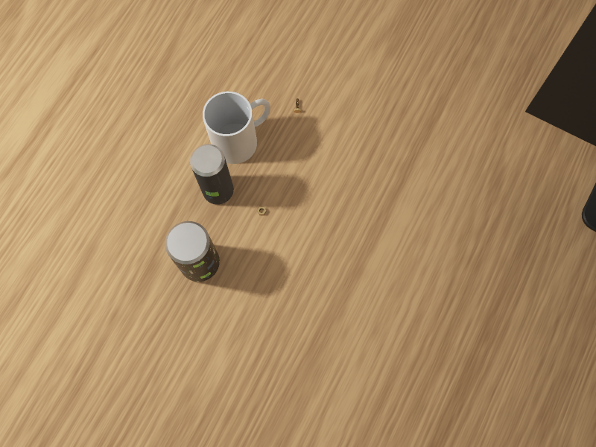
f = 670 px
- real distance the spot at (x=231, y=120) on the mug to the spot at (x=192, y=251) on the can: 11.3 in.
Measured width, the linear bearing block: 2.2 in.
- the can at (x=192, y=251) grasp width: 2.4 in.
